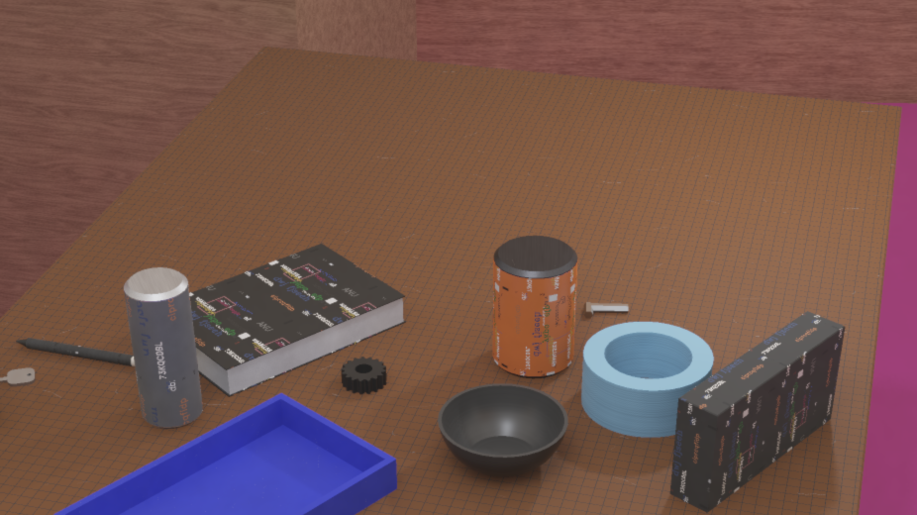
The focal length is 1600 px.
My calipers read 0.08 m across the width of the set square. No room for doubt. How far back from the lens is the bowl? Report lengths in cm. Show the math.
True size ≈ 10.4 cm
Endpoints: (440, 430), (565, 430)
Apparent size = 565 − 440 = 125 px
Distance = focal length × true size ÷ apparent size = 1600 × 10.4 ÷ 125 = 133.1 cm
